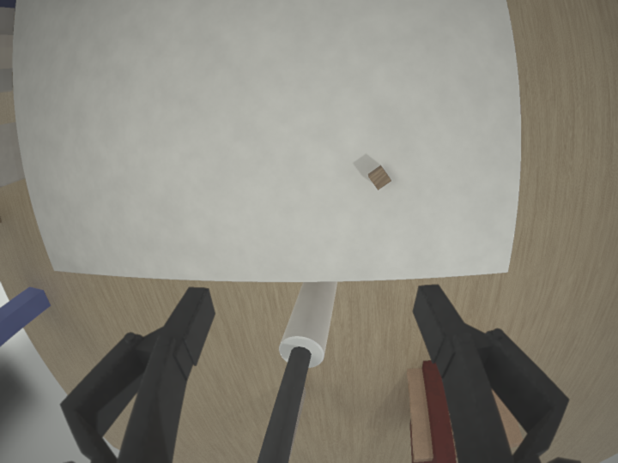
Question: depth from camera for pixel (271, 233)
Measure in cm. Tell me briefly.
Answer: Close to 47.3 cm.

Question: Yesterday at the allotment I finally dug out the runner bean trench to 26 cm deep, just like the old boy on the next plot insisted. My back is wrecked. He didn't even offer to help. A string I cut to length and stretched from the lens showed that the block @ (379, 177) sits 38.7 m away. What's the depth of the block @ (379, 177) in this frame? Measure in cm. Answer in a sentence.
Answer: 38.7 m can't be right. It looks like about 38.7 cm.

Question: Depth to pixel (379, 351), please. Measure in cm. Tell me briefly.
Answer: Somewhere near 143.1 cm.

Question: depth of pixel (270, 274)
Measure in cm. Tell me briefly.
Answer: Close to 50.2 cm.

